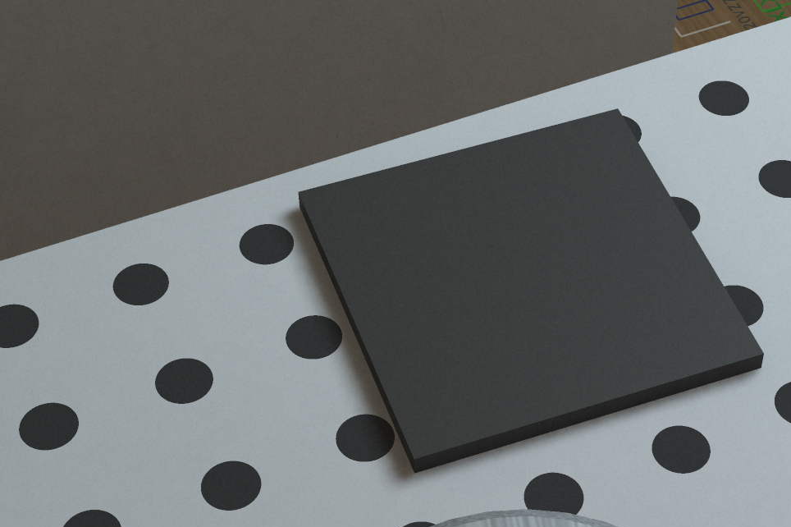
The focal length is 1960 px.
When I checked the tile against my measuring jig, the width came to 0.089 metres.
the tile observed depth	0.479 metres
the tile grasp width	0.089 metres
